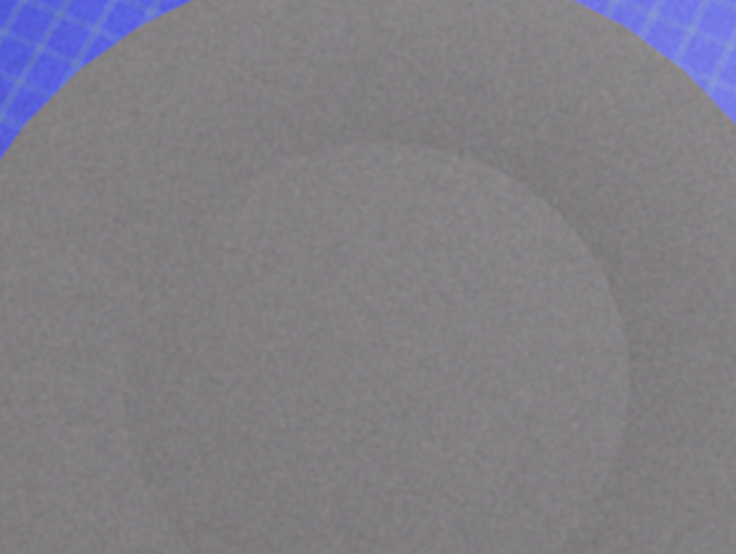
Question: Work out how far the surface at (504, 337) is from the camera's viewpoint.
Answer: 0.618 metres.

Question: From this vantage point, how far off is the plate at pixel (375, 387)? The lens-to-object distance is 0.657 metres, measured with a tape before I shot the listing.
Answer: 0.657 metres.

